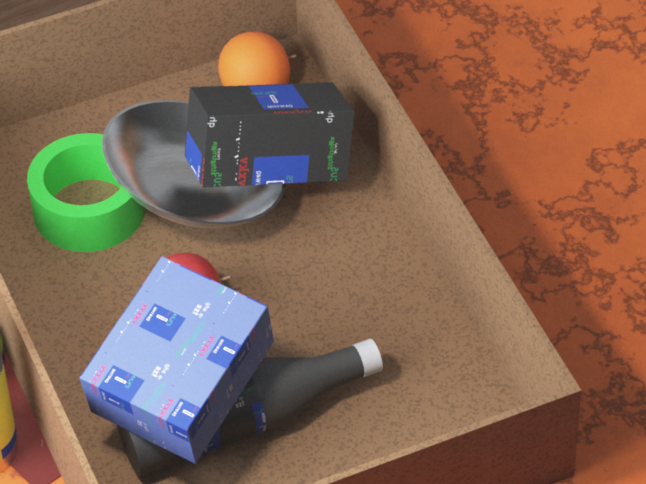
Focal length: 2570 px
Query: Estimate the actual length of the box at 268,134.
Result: approximately 0.15 m
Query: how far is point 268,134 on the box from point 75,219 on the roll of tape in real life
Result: approximately 0.19 m
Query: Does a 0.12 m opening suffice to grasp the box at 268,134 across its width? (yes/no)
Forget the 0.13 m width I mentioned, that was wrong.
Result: yes
